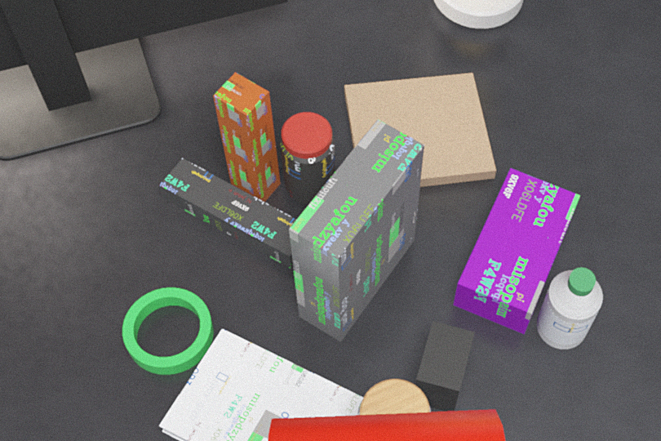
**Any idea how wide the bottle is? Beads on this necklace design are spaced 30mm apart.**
60mm

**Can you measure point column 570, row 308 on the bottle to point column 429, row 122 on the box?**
350mm

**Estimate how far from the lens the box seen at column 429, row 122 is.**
1358mm

